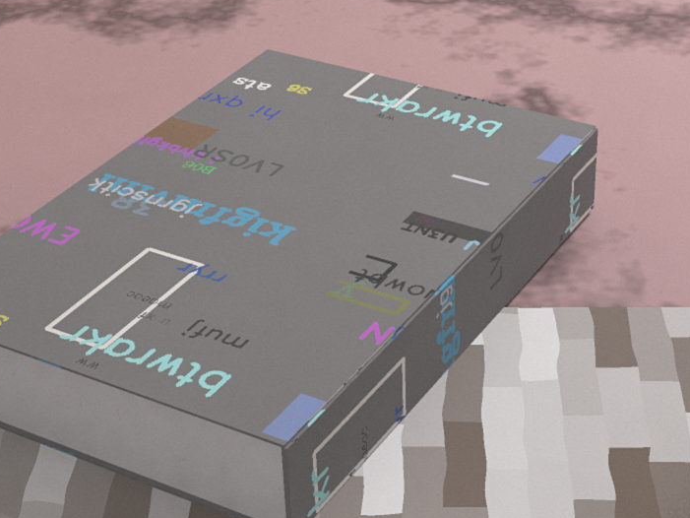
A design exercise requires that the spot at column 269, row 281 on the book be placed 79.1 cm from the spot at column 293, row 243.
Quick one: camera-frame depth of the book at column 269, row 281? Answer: Around 54.3 cm.
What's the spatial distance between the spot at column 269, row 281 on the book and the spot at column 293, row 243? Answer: Around 2.4 cm.
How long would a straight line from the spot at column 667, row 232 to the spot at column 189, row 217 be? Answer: Around 18.5 cm.
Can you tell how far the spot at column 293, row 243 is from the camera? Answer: Around 56.2 cm.
